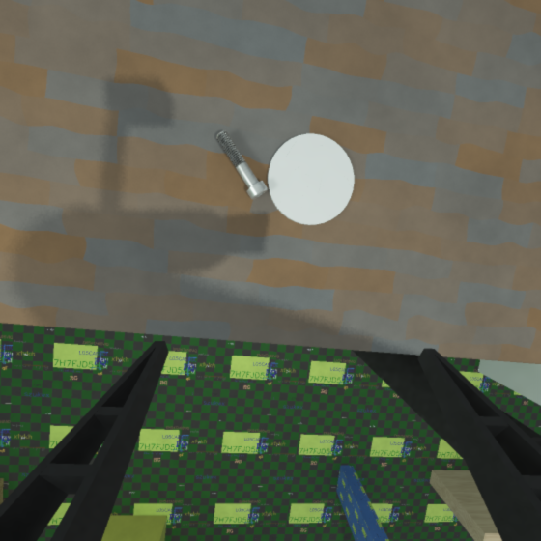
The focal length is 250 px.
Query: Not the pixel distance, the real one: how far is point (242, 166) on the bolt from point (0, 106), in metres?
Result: Around 0.22m.
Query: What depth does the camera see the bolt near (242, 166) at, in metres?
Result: Around 0.233m.
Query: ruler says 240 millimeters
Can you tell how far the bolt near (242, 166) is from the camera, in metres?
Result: 0.24m.
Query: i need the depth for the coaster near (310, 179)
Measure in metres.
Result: Around 0.259m.
